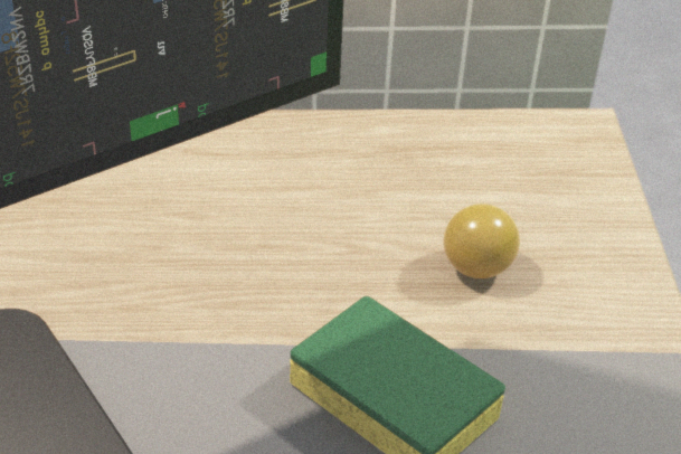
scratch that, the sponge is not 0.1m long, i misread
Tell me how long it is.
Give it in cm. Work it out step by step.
Distance from the camera ≈ 60.5 cm
Edges: (321, 327), (473, 440)
Size in the image = √((473 − 321)² + (440 − 327)²) = 189 px
Focal length ≈ 1180 px
Real size = distance from the camera × size in the image / focal length = 60.5 × 189 / 1180 = 9.7 cm
